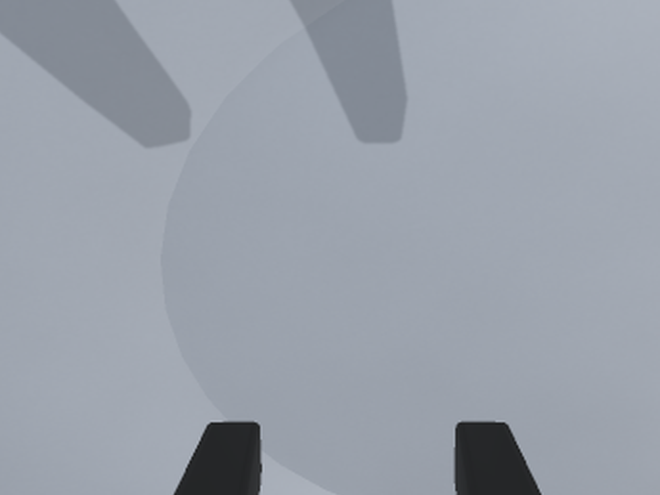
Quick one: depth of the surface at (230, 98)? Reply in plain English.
Depth: 0.142 metres.
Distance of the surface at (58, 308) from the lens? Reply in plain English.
Estimated at 0.162 metres.
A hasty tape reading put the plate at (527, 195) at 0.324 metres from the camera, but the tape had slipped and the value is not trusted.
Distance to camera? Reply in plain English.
0.15 metres.
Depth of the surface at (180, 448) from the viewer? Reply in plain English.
About 0.186 metres.
